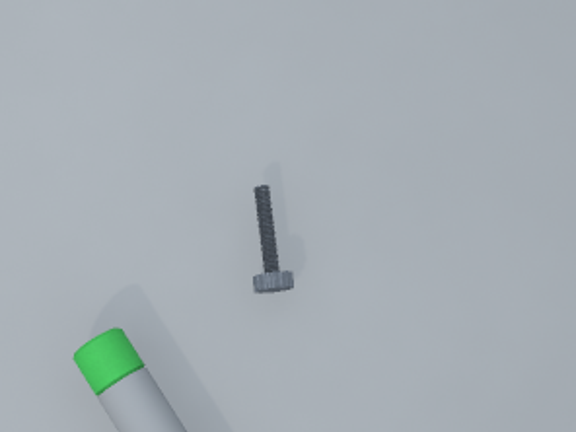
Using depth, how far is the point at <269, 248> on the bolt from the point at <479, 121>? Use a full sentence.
The Euclidean distance from the point at <269, 248> on the bolt to the point at <479, 121> measures 7.9 centimetres.
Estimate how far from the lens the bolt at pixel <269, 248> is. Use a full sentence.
The bolt at pixel <269, 248> sits 28.8 centimetres from the camera.
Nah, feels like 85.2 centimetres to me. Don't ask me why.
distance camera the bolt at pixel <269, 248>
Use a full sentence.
The camera sees the bolt at pixel <269, 248> at a depth of 28.8 centimetres.
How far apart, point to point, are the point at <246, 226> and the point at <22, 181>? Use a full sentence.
A straight line from the point at <246, 226> to the point at <22, 181> would be 7 centimetres long.
